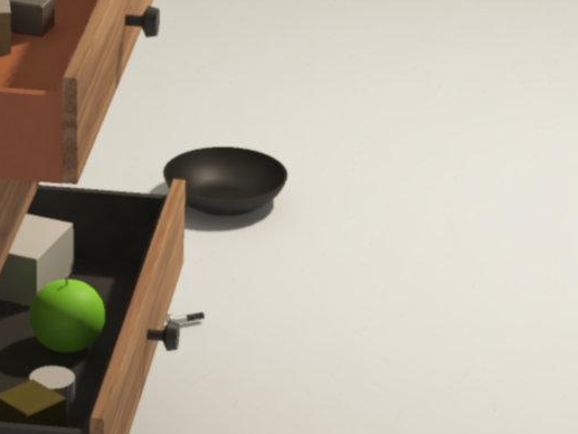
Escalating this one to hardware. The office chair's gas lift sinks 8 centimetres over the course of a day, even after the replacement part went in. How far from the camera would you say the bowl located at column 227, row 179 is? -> 318 centimetres
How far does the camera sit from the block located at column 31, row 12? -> 248 centimetres
